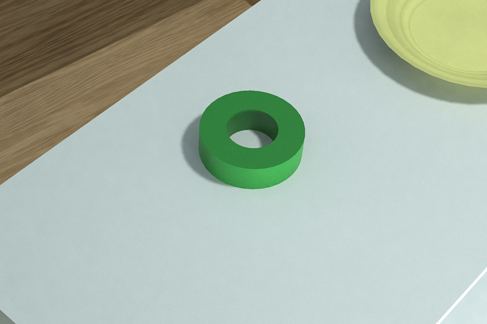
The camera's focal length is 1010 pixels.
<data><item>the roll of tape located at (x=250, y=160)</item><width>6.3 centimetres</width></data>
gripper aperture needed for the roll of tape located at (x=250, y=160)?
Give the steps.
Actual span = 6.3 cm (from the question)
So the width is 6.3 cm.
